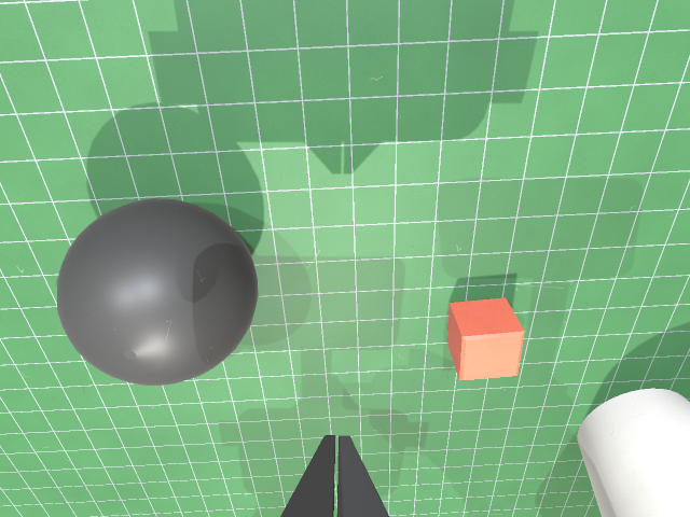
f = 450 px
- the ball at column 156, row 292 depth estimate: 13.2 centimeters
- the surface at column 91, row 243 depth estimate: 13.7 centimeters
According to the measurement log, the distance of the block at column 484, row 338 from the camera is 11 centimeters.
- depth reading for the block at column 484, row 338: 11 centimeters
